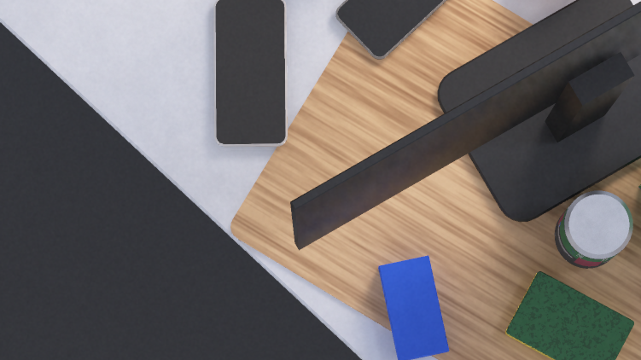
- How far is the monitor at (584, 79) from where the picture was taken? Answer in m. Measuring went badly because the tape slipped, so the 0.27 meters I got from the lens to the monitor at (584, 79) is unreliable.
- 2.51 meters.
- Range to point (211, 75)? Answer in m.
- 2.8 meters.
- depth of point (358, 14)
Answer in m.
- 2.79 meters.
